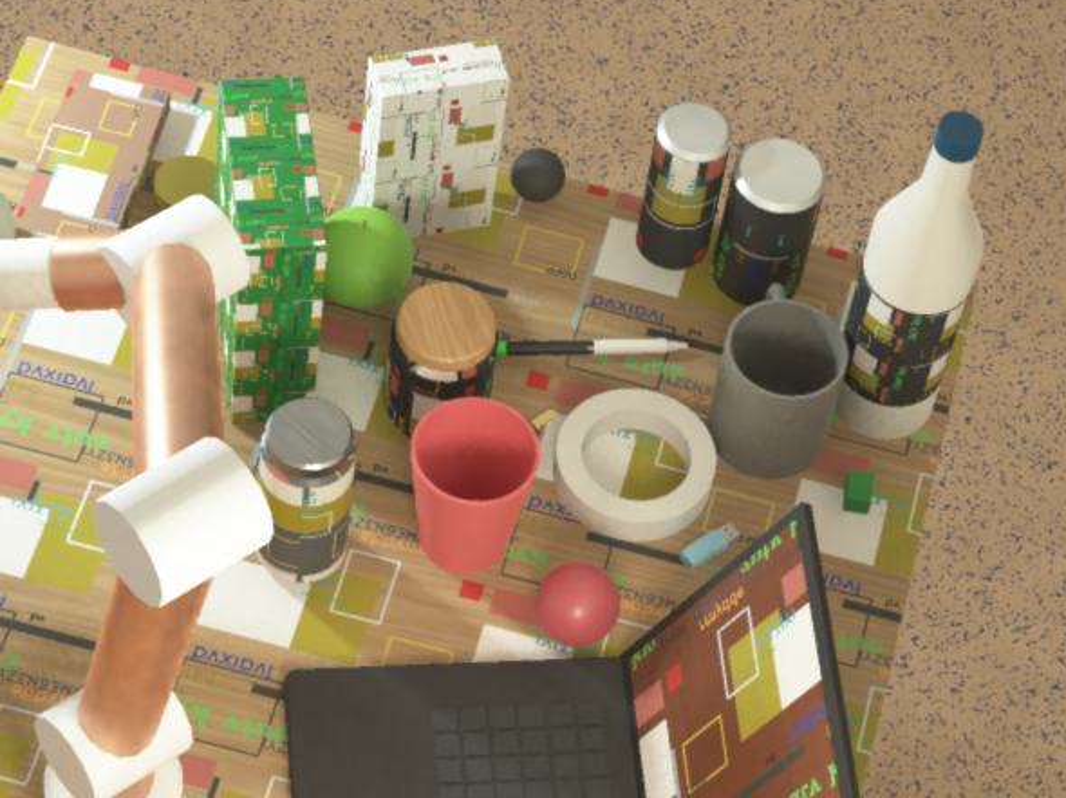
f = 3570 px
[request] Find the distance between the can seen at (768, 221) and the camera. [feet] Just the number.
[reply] 8.1
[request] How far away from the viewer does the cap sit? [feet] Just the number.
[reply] 8.3
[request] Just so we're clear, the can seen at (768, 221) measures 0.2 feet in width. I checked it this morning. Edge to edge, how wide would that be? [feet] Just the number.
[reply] 0.2
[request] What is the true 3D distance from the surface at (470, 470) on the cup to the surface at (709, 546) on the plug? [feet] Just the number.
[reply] 0.5
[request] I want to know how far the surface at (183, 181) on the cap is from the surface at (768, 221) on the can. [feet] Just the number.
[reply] 1.3
